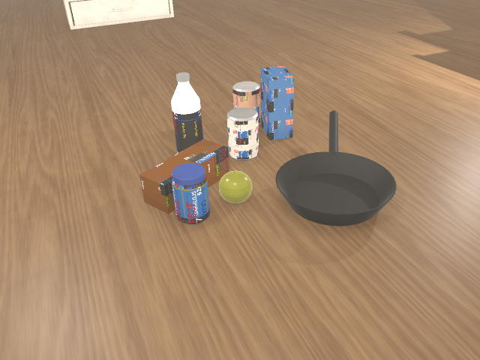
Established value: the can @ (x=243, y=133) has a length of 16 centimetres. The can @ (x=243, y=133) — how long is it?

16 centimetres.

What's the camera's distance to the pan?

The camera is 123.4 centimetres from the pan.

